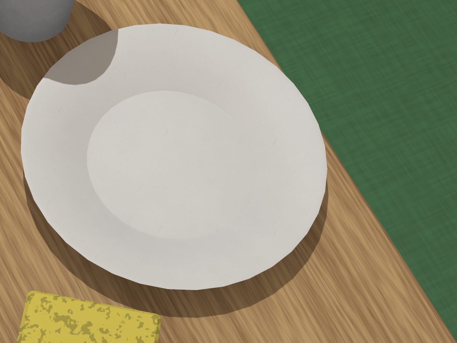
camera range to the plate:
77 cm
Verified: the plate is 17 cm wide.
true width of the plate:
17 cm
